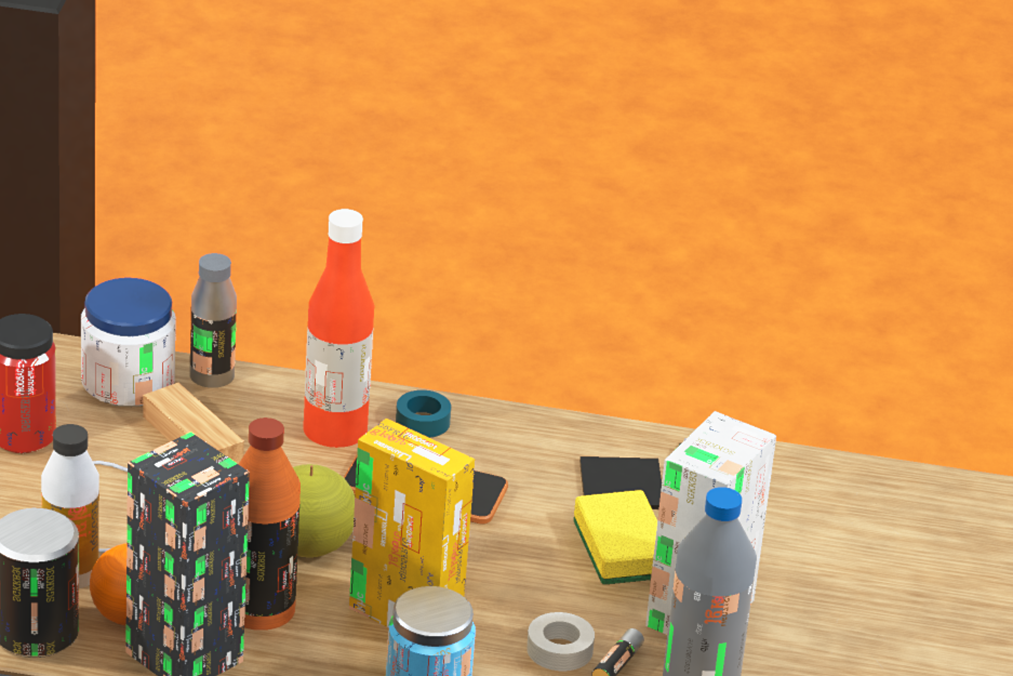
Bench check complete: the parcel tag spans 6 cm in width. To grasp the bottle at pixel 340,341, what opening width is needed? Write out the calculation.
Depth ≈ 336.5 cm
Endpoints: (307, 327), (372, 330)
Size in pixels = √((372 − 307)² + (330 − 327)²) = 65 px
Focal length ≈ 3710 px
Physical size = depth × size in pixels / focal length = 336.5 × 65 / 3710 = 5.9 cm
